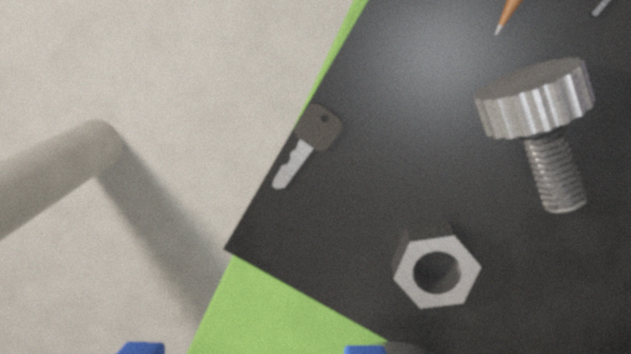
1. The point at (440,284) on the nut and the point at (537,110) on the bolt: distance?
11.2 cm.
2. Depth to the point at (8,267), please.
110.1 cm.
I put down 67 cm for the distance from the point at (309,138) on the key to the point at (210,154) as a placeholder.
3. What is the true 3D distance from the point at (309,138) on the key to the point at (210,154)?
73.2 cm.
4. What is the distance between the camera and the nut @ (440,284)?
30.2 cm.
